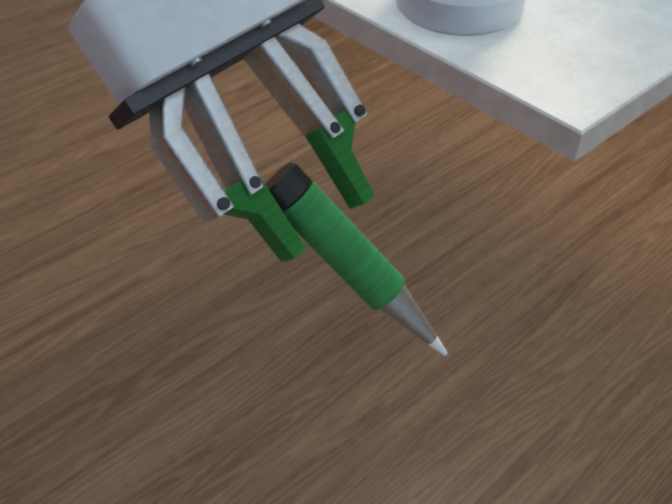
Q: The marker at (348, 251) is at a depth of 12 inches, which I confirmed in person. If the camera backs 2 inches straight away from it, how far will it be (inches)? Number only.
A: 14
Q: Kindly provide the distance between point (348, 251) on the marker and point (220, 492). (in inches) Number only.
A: 41.4
